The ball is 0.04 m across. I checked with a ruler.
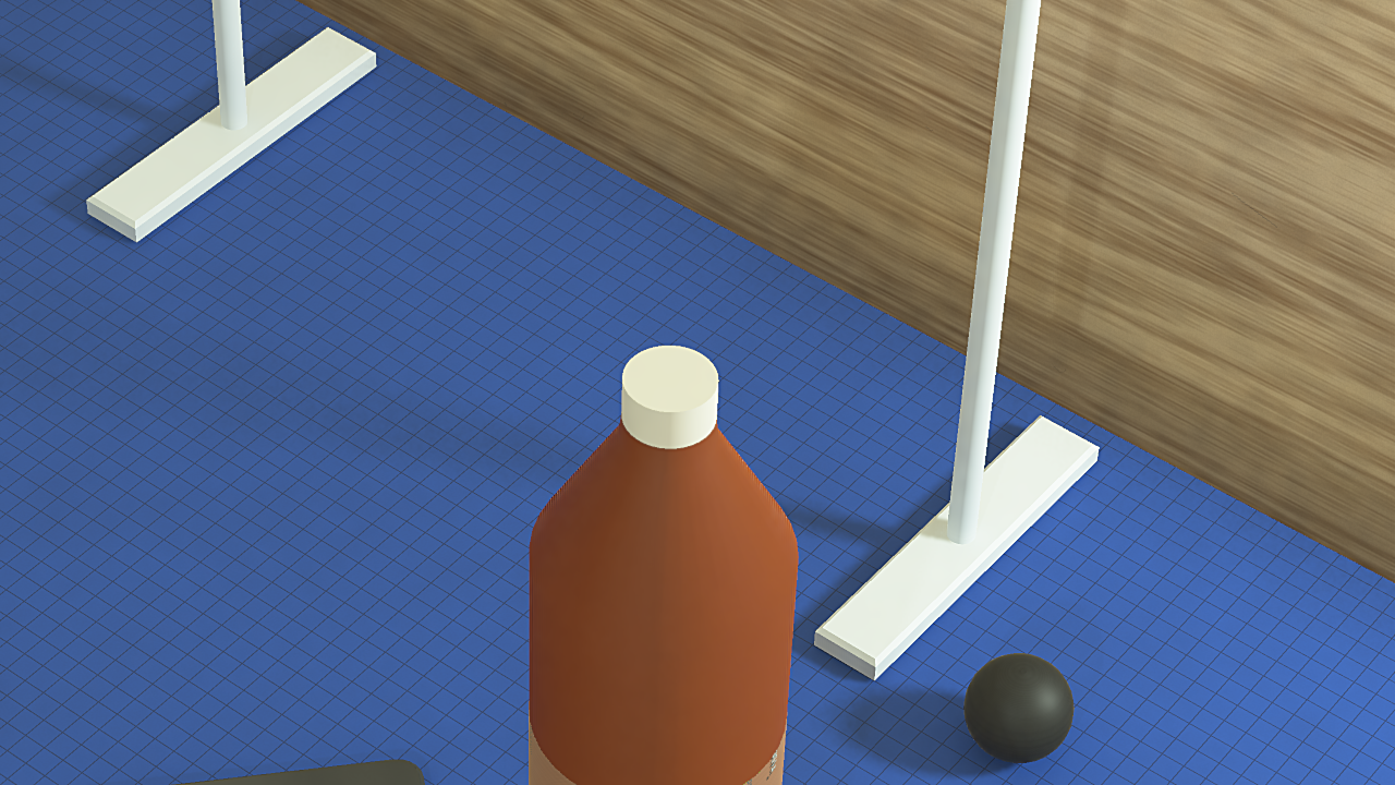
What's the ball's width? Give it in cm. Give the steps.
True size ≈ 4.0 cm (given)
No estimate is needed, so the answer is 4.0 cm.
